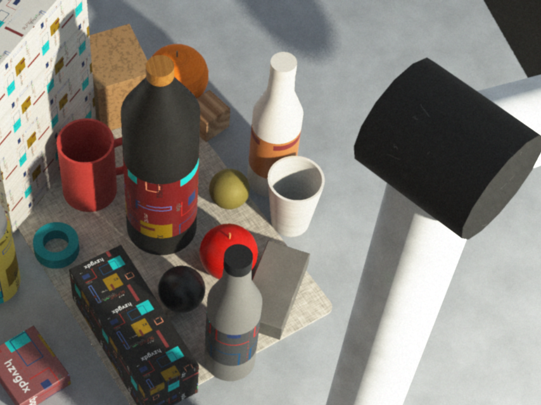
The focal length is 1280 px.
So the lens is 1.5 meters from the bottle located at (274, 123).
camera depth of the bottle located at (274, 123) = 1.5 meters.
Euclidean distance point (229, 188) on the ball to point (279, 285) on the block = 0.14 meters.
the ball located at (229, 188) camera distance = 1.57 meters.
